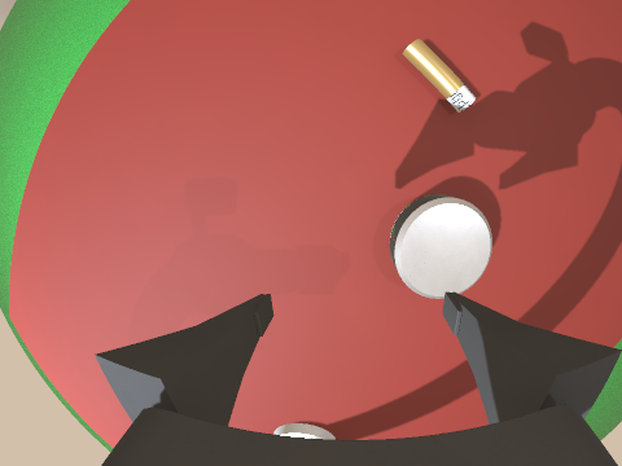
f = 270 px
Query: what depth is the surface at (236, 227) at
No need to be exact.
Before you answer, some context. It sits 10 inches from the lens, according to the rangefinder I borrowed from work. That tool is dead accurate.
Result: 10 inches.
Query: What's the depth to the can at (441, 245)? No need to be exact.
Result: Around 8 inches.
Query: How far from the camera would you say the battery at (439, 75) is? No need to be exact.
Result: Around 7 inches.
